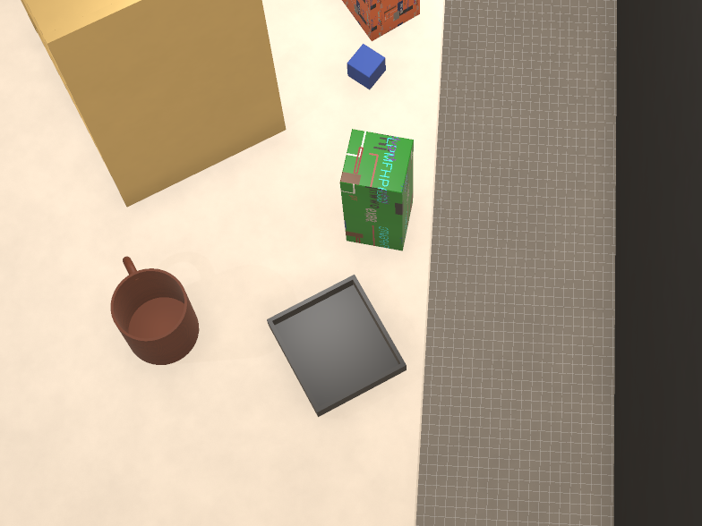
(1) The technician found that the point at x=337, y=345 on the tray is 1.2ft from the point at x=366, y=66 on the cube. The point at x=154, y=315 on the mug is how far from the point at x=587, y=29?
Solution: about 4ft
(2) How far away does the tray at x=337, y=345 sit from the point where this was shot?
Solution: about 5.6ft
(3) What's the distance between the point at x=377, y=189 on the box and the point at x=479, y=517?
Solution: about 3ft
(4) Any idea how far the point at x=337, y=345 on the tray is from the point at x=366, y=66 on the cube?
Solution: 1.2ft
